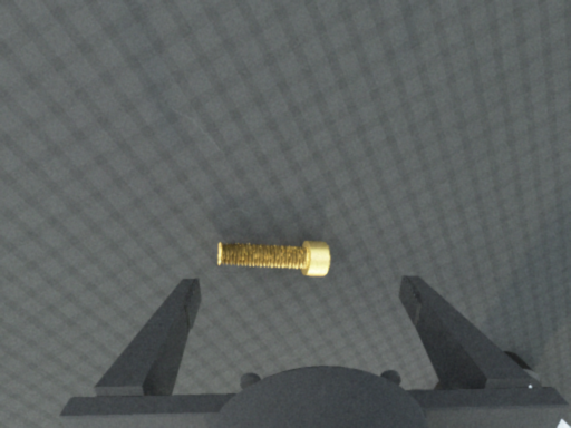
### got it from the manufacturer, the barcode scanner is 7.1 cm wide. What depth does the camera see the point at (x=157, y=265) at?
about 17 cm

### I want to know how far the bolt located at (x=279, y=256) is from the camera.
about 16.6 cm

